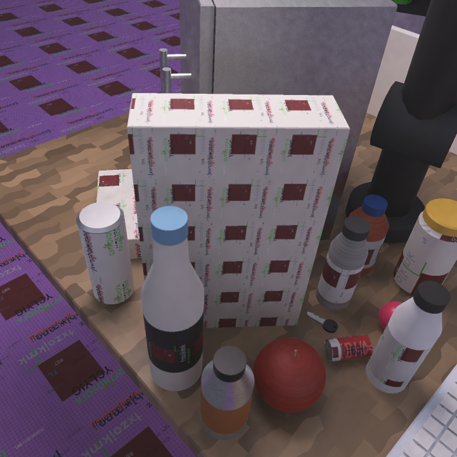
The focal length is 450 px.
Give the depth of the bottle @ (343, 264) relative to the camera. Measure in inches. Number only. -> 21.2
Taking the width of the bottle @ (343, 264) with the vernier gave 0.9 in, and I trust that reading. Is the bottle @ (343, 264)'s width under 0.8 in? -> No
